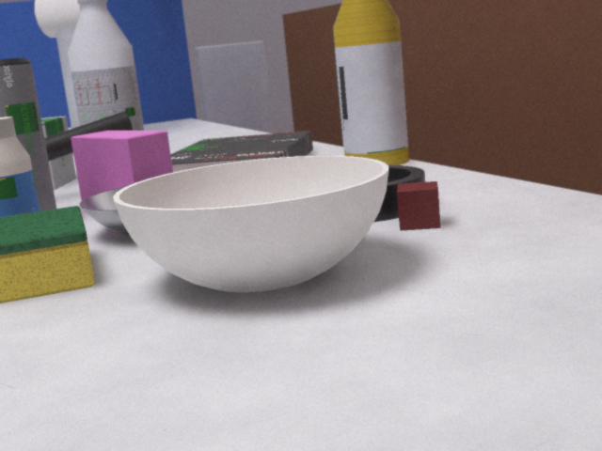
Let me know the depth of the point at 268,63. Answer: Measured from the camera, the point at 268,63 is 400.7 centimeters away.
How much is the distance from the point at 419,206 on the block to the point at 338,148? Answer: A straight line from the point at 419,206 on the block to the point at 338,148 would be 42.2 centimeters long.
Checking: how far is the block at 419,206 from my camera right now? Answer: Relative to the camera, the block at 419,206 sits at a depth of 50 centimeters.
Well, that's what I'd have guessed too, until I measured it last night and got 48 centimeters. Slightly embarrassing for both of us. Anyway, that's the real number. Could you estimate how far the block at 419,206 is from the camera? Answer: The camera sees the block at 419,206 at a depth of 48 centimeters.
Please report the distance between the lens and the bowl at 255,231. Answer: The bowl at 255,231 has a depth from the camera of 34.8 centimeters.
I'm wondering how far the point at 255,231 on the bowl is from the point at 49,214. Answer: The segment joining the point at 255,231 on the bowl and the point at 49,214 has a length of 18.9 centimeters.
